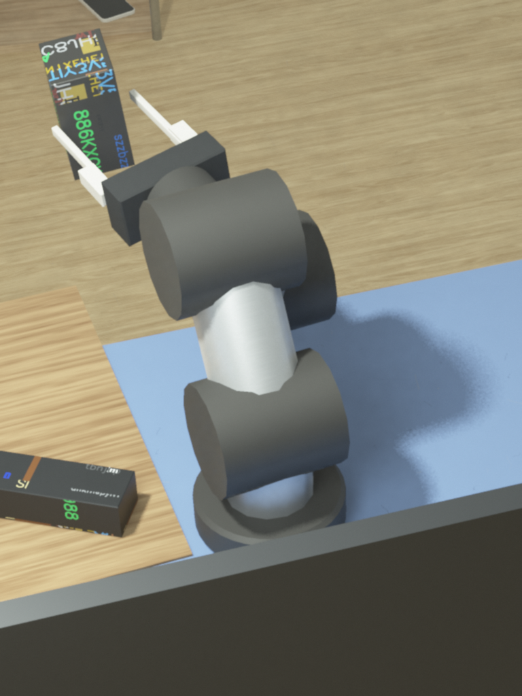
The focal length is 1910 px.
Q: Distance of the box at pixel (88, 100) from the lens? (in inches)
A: About 72.4 inches.
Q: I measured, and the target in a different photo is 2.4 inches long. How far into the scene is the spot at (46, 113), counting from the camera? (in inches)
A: Somewhere near 130.8 inches.
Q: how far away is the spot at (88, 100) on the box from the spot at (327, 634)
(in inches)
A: Straight line: 32.5 inches.
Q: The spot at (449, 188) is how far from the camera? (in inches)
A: Approximately 122 inches.
